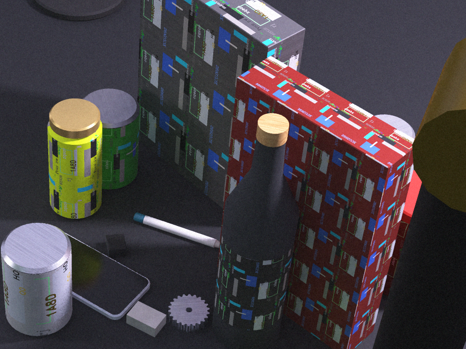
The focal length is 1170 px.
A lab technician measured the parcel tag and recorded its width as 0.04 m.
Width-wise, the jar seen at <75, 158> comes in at 0.06 m.
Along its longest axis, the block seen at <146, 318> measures 0.04 m.
